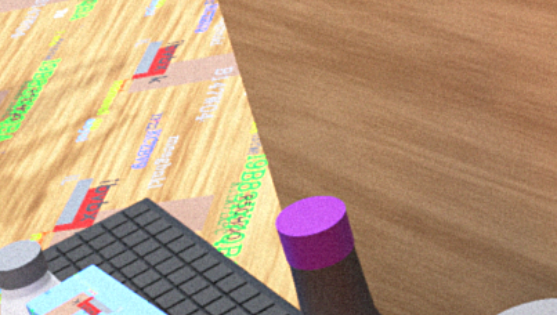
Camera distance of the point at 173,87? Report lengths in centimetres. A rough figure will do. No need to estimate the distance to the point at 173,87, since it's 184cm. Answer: 184
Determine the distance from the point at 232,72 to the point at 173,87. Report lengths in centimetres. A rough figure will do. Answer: 8
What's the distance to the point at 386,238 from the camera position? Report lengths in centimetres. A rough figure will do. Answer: 111
